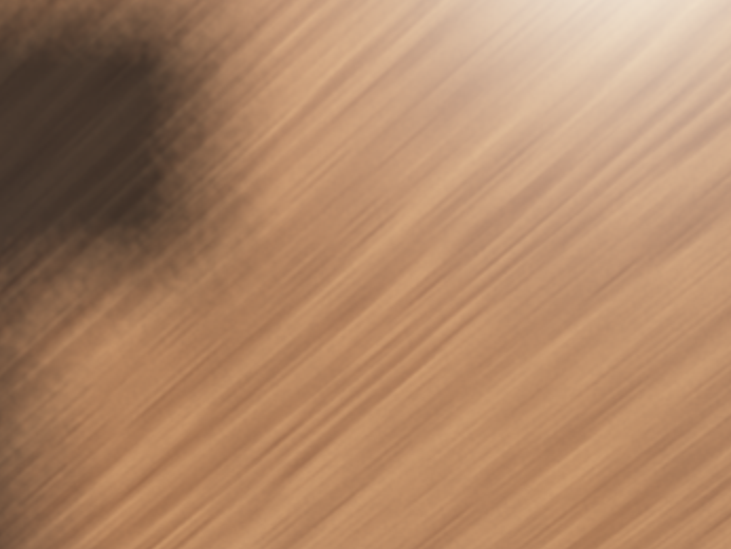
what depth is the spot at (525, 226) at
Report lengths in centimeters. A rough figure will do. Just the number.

13

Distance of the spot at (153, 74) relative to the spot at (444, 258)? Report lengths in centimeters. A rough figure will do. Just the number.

4

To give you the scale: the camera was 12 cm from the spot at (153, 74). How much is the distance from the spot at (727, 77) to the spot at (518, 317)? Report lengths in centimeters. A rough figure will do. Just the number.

4

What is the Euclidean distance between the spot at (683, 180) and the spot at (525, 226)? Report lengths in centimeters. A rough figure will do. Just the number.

2

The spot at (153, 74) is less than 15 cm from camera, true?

Yes

